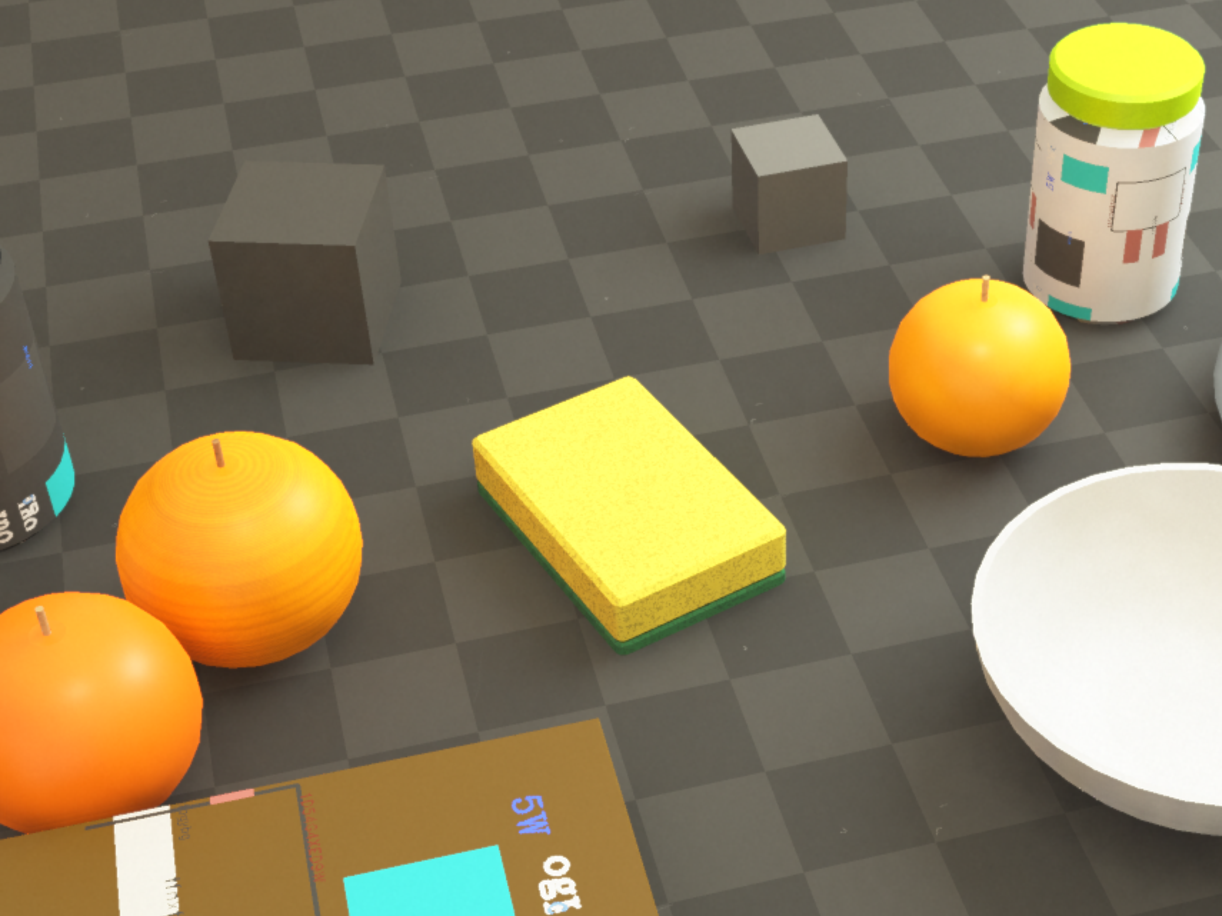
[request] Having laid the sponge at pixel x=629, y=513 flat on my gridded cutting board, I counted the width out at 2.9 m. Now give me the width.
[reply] Roughly 0.073 m. The 2.9 m figure must have the wrong number or unit.
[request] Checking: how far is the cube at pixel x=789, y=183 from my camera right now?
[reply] Around 0.888 m.
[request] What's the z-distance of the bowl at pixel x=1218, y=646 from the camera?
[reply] Around 0.722 m.
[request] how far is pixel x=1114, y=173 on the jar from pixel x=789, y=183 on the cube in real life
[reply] Around 0.144 m.
